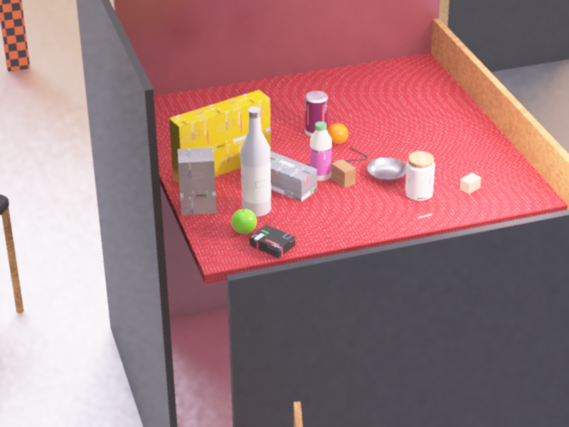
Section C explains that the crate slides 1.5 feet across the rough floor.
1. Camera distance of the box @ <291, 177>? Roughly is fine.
~12 feet
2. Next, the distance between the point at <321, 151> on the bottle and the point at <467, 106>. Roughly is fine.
~2 feet
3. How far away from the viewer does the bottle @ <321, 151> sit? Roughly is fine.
~12 feet
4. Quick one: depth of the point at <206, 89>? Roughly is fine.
~13 feet
